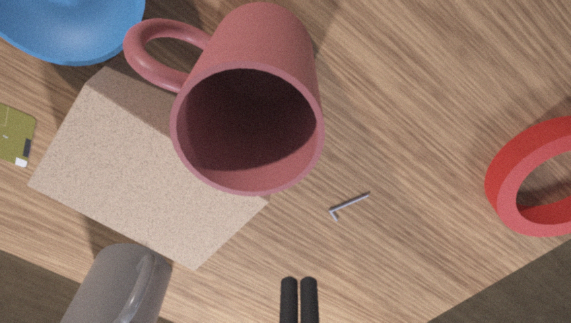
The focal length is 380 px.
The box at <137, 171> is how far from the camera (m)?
0.256

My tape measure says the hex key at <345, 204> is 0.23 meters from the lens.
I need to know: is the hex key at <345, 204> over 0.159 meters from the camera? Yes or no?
Yes

